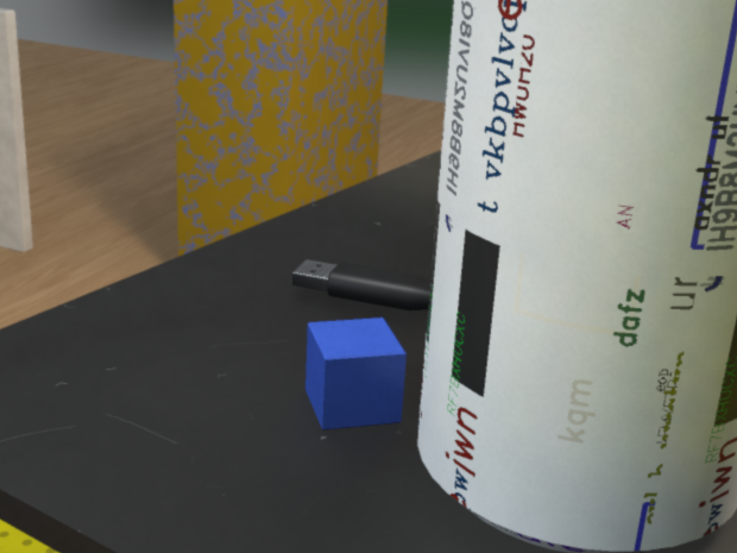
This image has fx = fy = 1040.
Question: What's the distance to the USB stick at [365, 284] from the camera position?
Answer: 32 cm

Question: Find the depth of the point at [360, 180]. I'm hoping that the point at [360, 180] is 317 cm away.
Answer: 308 cm

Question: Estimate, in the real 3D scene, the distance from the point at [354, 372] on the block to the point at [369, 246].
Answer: 12 cm

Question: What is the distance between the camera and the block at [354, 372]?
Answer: 25 cm

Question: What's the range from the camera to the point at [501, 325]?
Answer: 20 cm

